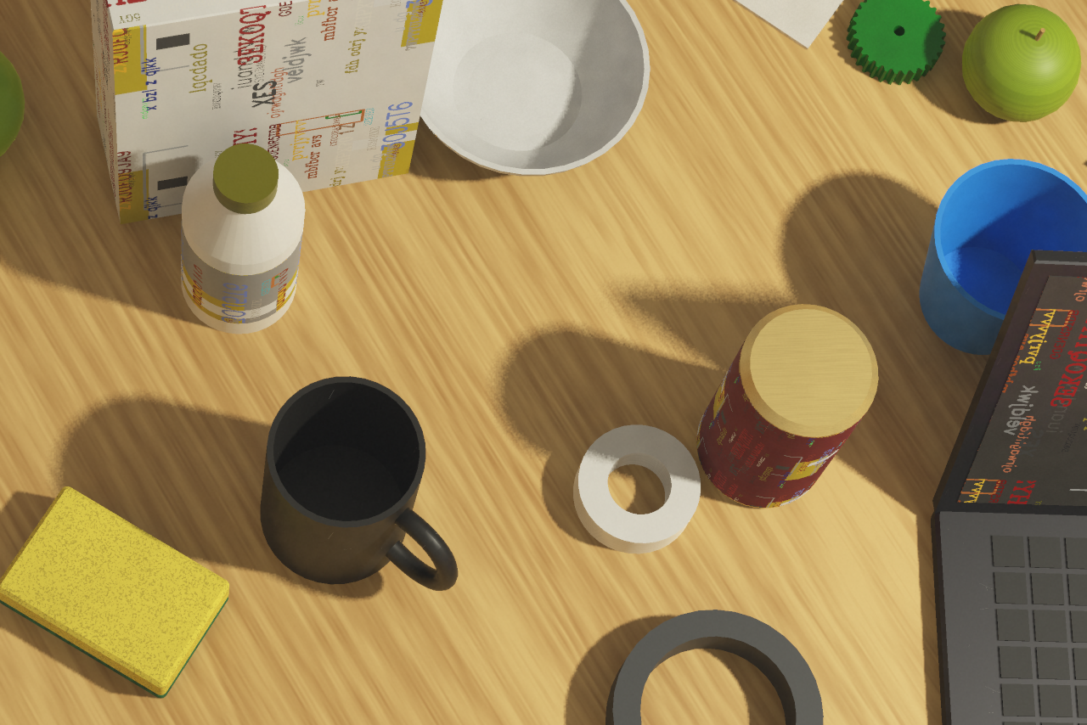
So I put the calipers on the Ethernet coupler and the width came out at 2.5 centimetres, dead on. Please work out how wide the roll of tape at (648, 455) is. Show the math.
Depth ≈ 137.4 cm
Edge pixels: (584, 457), (688, 520)
Size in the image = √((688 − 584)² + (520 − 457)²) = 122 px
Focal length ≈ 2780 px
True size = depth × size in the image / focal length = 137.4 × 122 / 2780 = 6.0 cm
